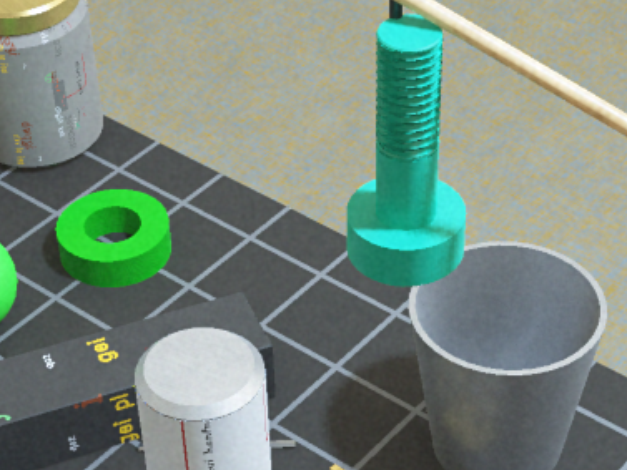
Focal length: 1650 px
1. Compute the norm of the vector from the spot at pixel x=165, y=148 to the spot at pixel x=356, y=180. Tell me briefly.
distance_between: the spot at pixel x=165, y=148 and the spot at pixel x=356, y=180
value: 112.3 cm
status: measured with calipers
112.3 cm
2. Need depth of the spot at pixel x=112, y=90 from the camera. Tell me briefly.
207.1 cm from the camera.
